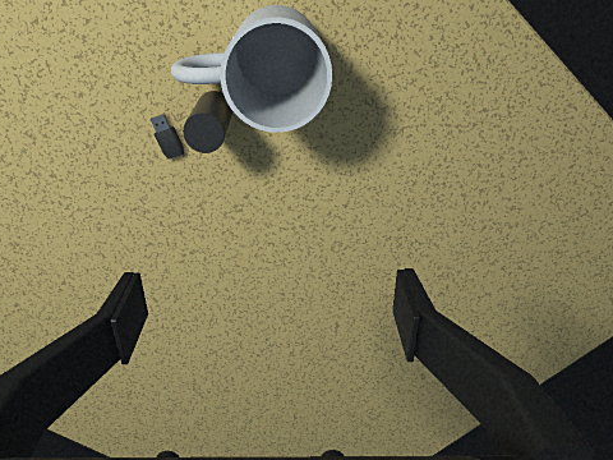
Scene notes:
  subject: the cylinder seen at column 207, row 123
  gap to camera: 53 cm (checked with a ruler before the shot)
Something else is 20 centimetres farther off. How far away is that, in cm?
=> 73 centimetres
